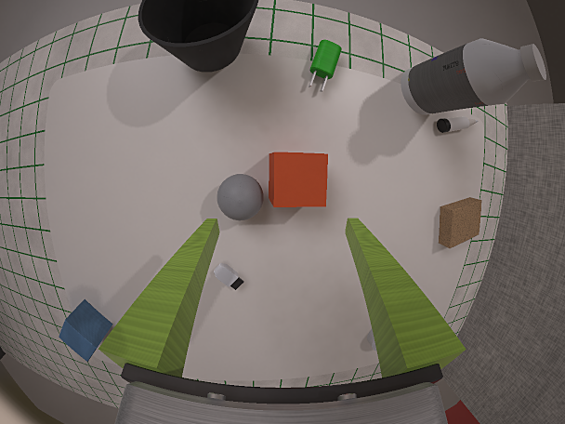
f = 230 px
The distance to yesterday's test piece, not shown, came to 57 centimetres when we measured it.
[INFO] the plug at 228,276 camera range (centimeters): 23
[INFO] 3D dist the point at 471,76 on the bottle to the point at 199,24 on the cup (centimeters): 26
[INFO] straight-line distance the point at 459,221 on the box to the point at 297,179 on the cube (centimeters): 24
